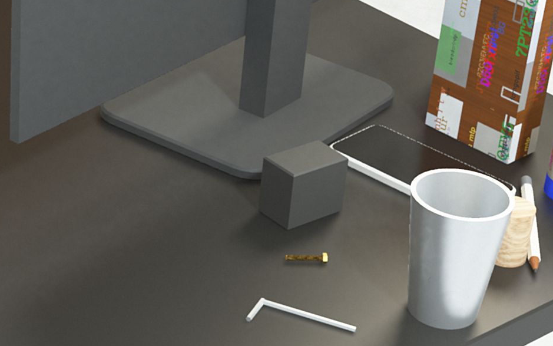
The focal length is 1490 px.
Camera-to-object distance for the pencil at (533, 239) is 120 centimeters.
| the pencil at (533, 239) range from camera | 120 centimeters |
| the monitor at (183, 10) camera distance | 122 centimeters |
